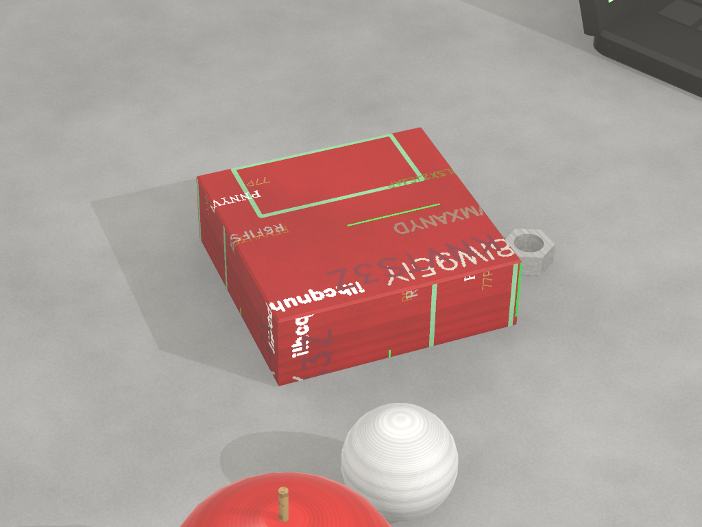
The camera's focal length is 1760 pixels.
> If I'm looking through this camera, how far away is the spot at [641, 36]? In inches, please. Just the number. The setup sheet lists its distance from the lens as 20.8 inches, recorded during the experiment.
20.8
